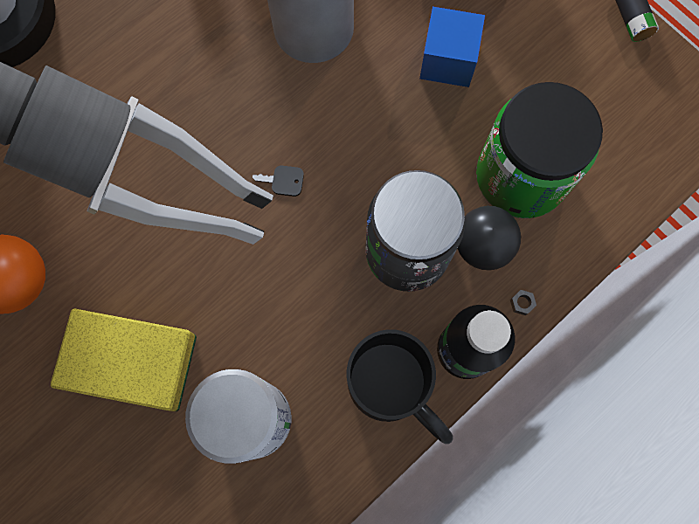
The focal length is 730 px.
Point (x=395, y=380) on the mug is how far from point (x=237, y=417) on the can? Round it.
17 centimetres

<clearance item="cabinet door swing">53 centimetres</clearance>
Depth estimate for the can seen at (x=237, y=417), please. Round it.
52 centimetres

